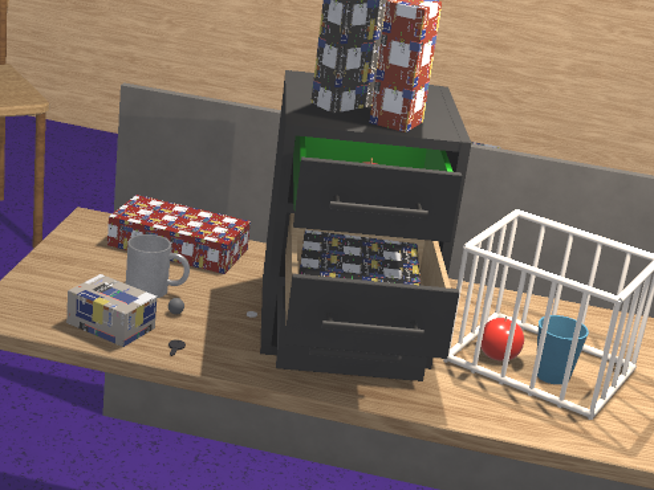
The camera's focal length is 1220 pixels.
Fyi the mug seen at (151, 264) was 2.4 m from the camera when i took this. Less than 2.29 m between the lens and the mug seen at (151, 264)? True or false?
False.
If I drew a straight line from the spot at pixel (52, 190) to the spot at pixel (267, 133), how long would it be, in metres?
2.02 m.
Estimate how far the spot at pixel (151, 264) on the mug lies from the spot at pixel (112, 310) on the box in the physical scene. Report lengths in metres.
0.19 m.
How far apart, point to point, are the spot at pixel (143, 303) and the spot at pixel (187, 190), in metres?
0.83 m.
